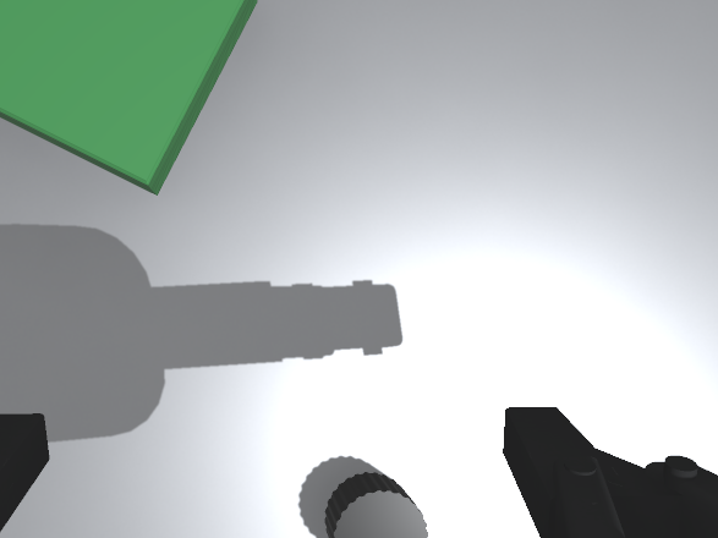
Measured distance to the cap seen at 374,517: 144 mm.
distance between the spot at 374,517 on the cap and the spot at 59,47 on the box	105 mm
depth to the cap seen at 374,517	144 mm
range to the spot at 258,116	155 mm
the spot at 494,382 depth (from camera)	163 mm
